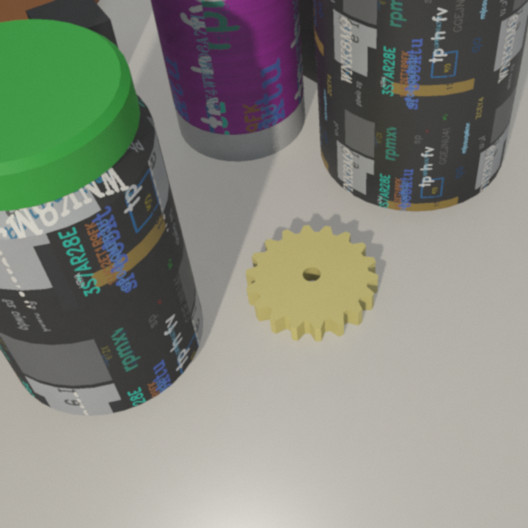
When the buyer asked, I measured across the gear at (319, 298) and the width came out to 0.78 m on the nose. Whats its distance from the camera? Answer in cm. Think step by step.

0.78 m can't be right, so I'll go by the picture.
Physical size: about 4.8 cm
Endpoints: (247, 280), (377, 285)
Size in pixels = sqrt((377 - 247)^2 + (285 - 280)^2) = 130 px
Focal length: about 810 px
Depth = focal length * physical size / size in pixels = 810 * 4.8 / 130 = 29.9 cm
